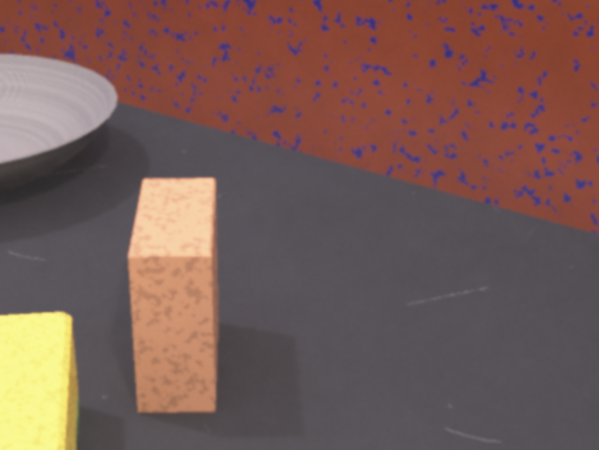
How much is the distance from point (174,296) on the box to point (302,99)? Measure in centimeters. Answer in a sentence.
That's roughly 42.5 cm.
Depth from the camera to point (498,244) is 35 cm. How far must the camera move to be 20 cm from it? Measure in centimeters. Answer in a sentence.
That comes to 15 cm.
